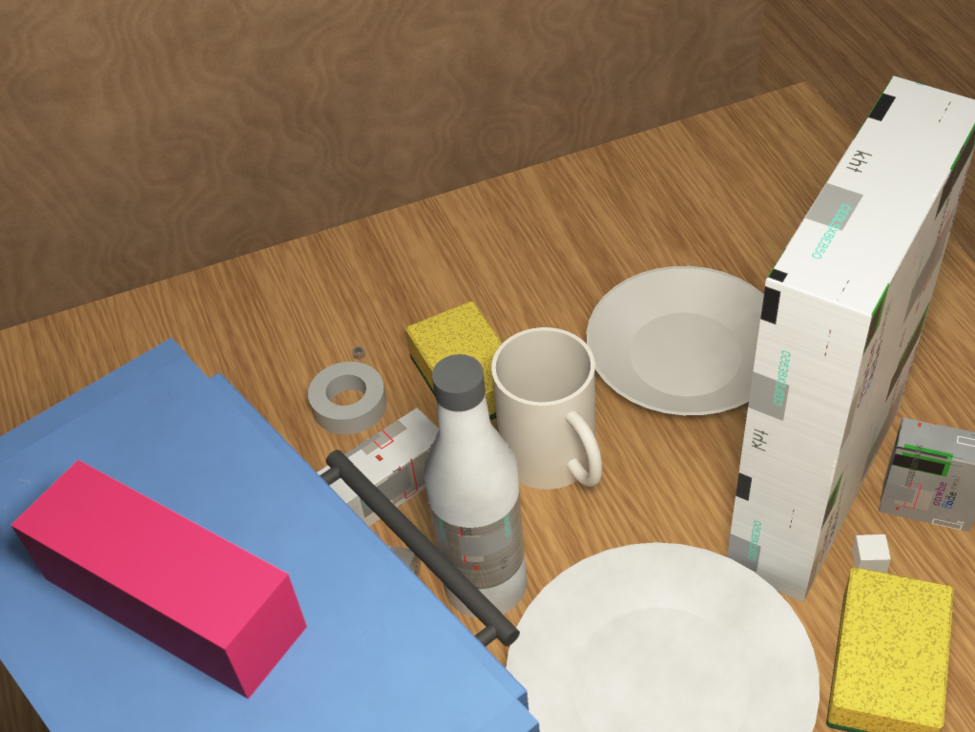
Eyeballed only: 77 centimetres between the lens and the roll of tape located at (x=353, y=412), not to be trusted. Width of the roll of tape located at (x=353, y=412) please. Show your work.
Depth ≈ 102.2 cm
Edges: (311, 407), (383, 389)
Size in the image = √((383 − 311)² + (407 − 389)²) = 74 px
Focal length ≈ 1300 px
Physical size = depth × size in the image ÷ focal length = 102.2 × 74 ÷ 1300 = 5.8 cm
